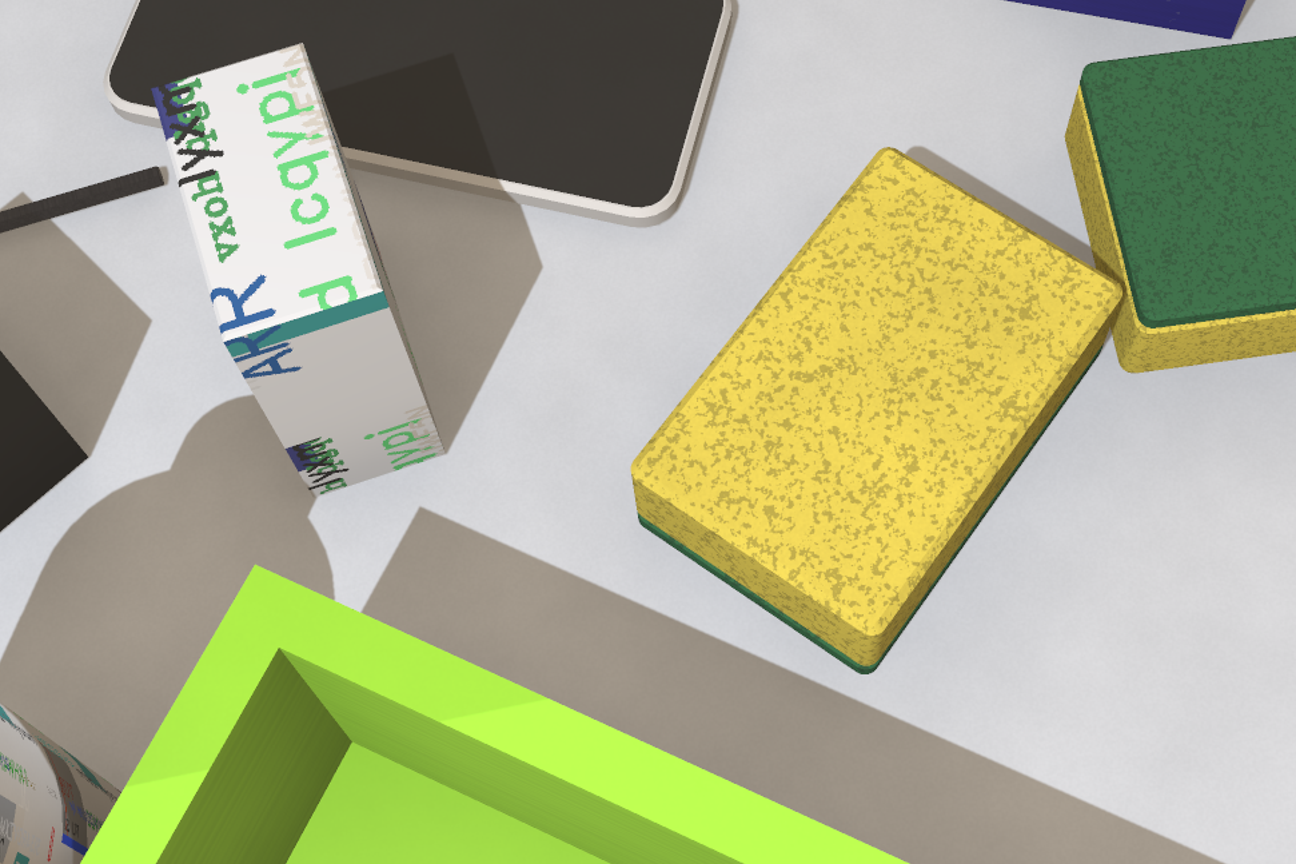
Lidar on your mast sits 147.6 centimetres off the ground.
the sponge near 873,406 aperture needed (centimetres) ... 6.7
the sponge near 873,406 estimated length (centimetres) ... 10.3
